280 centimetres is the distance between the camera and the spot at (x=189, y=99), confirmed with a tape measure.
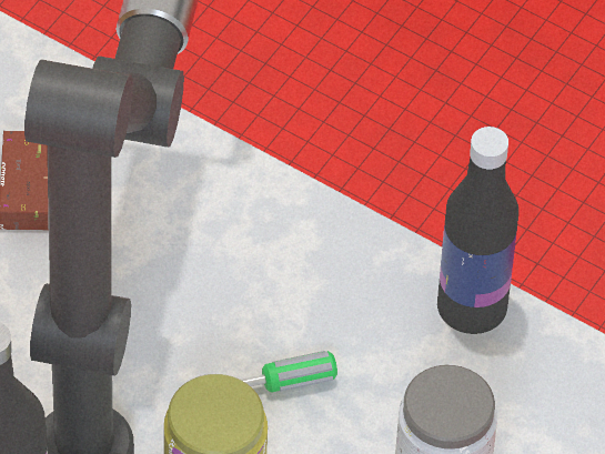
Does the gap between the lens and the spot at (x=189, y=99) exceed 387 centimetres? Nope
